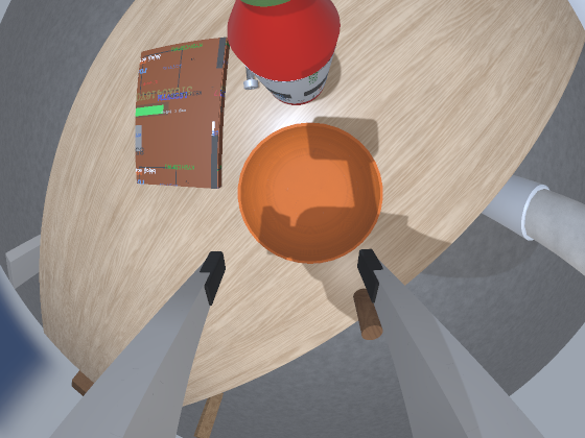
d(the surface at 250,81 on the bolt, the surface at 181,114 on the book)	8.6 cm
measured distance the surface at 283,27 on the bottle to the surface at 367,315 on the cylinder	27.3 cm
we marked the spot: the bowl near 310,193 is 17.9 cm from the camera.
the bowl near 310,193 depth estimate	17.9 cm
